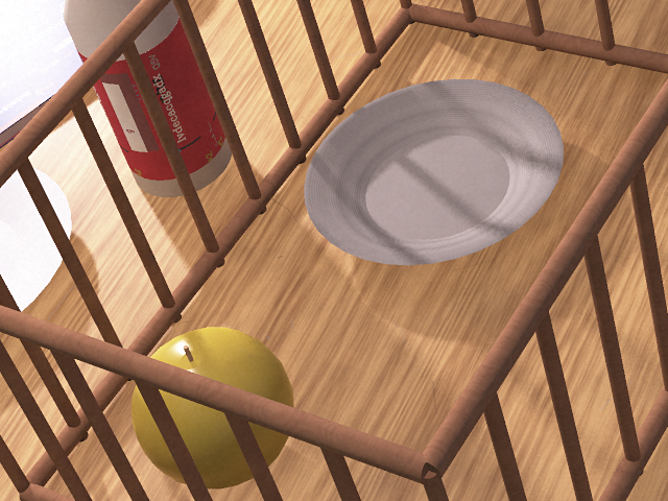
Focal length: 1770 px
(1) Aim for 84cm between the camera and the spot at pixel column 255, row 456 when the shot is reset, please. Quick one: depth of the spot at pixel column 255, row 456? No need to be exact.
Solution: 76cm
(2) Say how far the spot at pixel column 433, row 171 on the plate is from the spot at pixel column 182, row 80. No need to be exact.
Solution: 16cm
